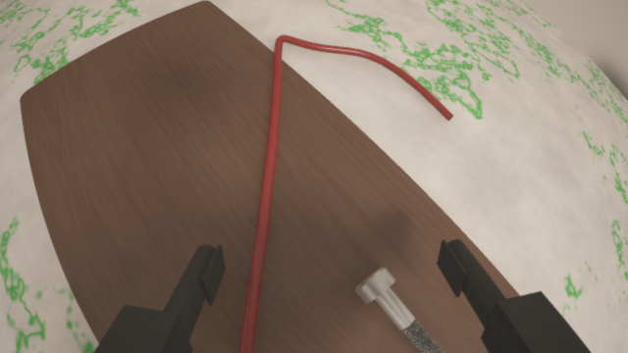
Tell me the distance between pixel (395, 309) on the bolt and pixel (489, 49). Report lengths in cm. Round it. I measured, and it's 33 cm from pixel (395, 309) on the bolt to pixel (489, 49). 33 cm
